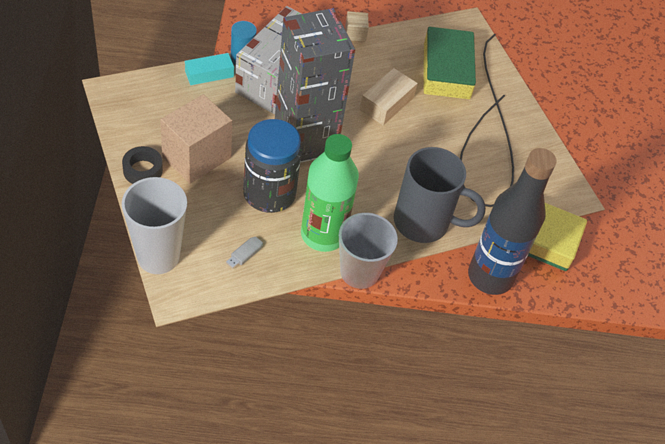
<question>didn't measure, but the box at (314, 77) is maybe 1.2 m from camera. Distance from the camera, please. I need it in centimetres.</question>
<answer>116.3</answer>
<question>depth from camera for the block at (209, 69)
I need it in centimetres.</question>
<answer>134.5</answer>
